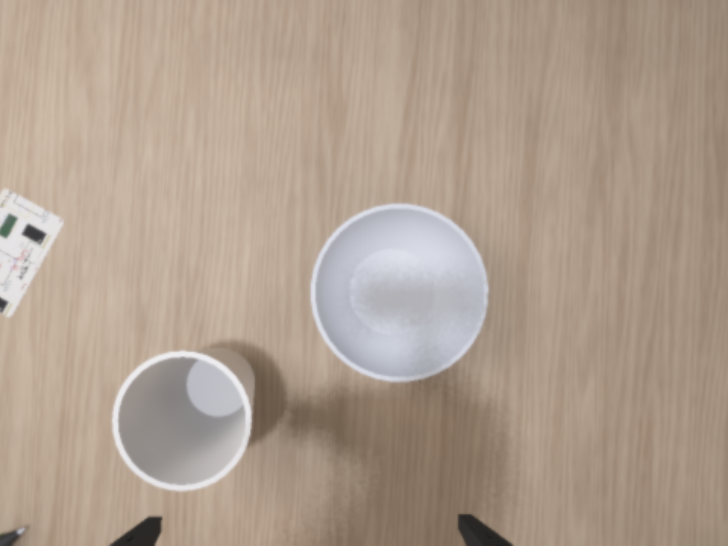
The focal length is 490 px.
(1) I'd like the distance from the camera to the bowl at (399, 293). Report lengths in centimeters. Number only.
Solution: 38.2
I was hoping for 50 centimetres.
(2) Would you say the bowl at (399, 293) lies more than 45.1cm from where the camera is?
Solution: No.
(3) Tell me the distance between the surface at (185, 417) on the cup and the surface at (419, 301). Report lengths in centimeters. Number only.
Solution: 19.3
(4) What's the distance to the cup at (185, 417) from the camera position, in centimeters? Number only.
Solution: 34.3
